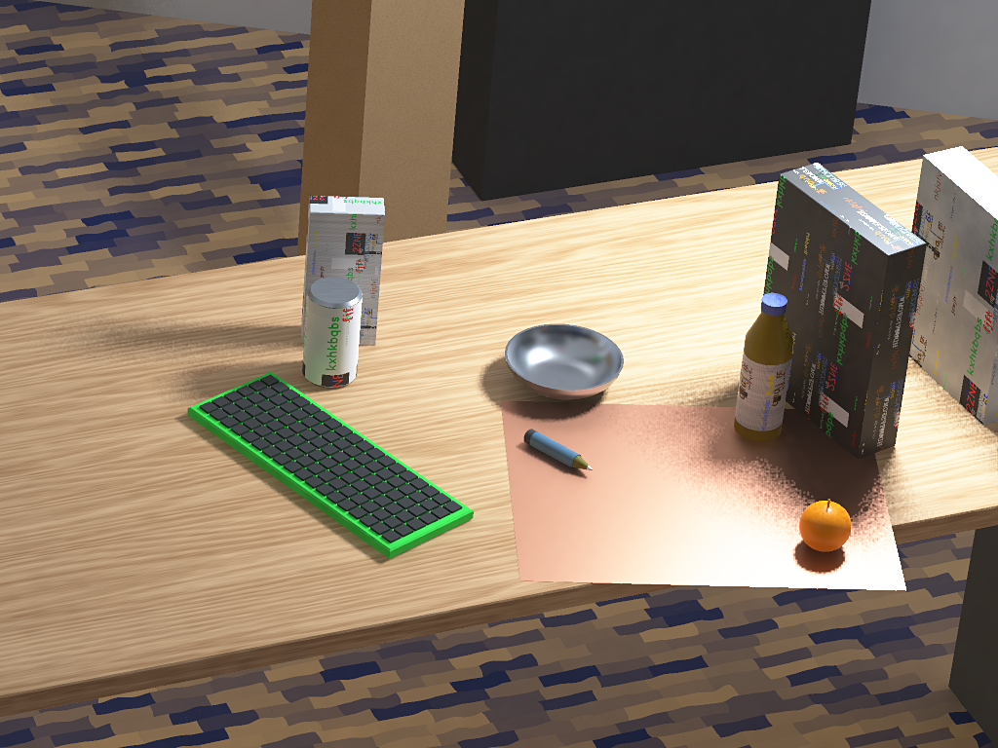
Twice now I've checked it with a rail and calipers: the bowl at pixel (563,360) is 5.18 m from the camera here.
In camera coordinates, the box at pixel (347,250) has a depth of 5.11 m.
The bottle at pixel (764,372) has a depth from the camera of 5.02 m.
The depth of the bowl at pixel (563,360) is 5.18 m.
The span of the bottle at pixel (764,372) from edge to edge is 0.06 m.
